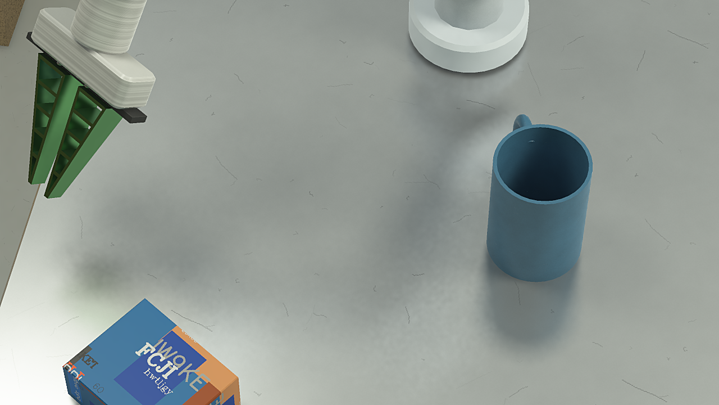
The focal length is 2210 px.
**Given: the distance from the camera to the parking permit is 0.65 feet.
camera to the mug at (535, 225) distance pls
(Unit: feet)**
5.6

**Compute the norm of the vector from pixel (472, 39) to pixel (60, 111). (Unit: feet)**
1.2

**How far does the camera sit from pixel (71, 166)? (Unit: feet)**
5.6

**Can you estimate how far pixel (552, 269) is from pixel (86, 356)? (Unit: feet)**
1.2

